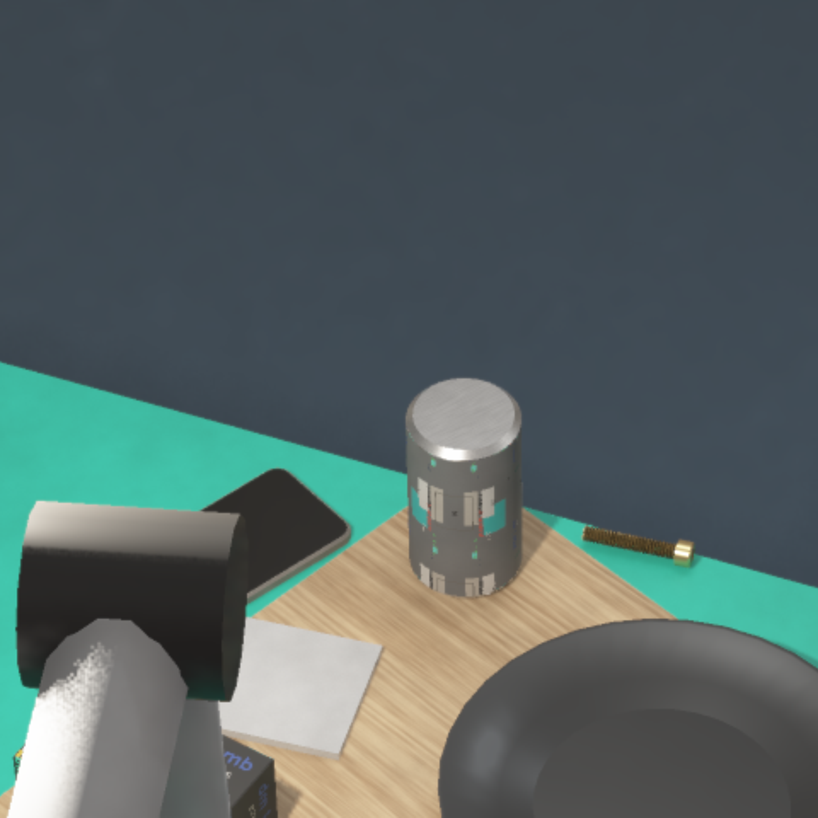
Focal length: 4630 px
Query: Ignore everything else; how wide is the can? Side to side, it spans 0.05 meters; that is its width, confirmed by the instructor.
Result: 0.05 meters
